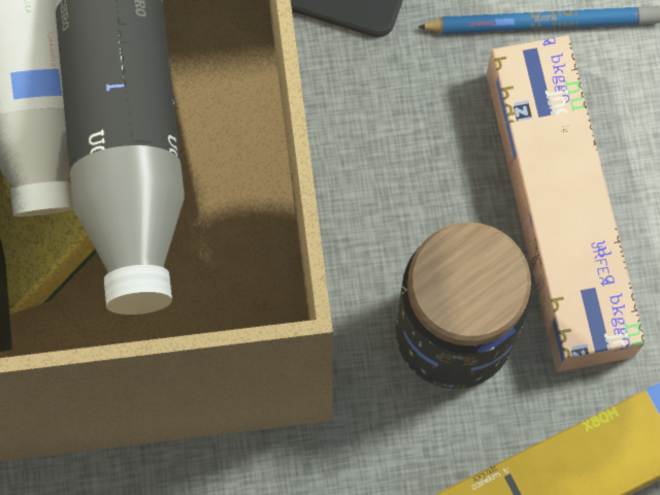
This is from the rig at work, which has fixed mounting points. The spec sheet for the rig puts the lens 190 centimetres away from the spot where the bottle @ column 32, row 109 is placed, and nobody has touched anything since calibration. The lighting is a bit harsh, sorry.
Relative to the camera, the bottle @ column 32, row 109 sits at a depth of 190 centimetres.
